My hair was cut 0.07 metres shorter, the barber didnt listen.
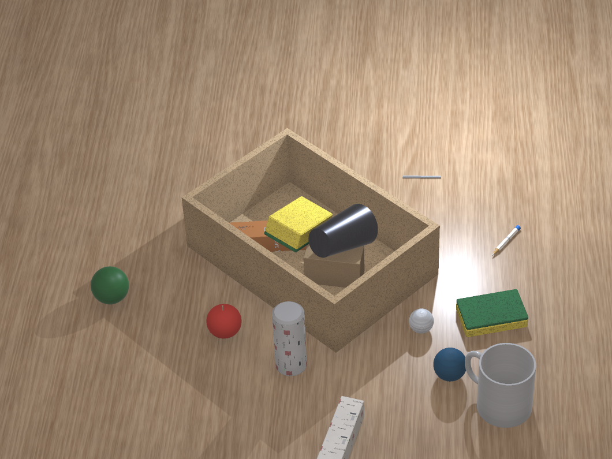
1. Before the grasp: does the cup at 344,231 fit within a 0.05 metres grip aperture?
No.
